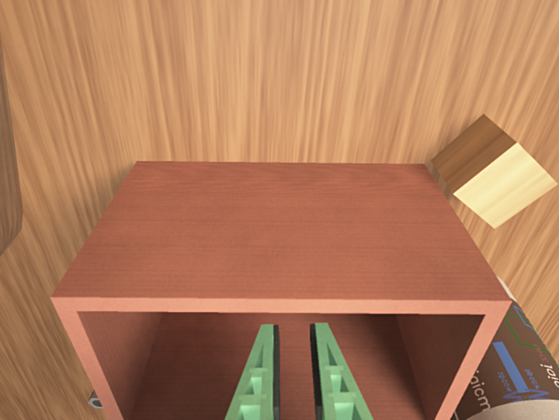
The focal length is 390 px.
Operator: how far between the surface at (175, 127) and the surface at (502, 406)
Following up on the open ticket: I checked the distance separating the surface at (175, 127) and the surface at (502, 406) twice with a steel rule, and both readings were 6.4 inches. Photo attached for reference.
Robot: 6.4 inches
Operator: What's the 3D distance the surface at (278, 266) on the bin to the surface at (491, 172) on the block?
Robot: roughly 3.3 inches
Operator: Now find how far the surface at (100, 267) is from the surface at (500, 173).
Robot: roughly 5.2 inches
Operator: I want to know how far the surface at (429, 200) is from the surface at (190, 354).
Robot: roughly 4.5 inches
